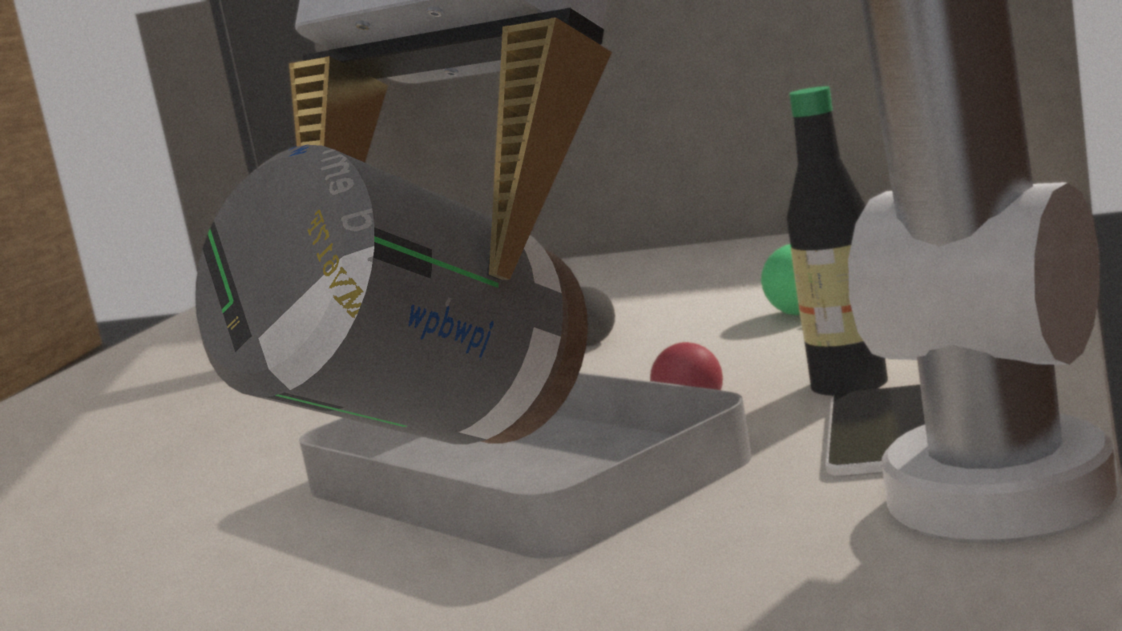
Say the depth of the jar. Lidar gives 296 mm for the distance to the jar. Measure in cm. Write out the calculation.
Distance from the camera ≈ 29.6 cm (given)
No estimate is needed, so the answer is 29.6 cm.
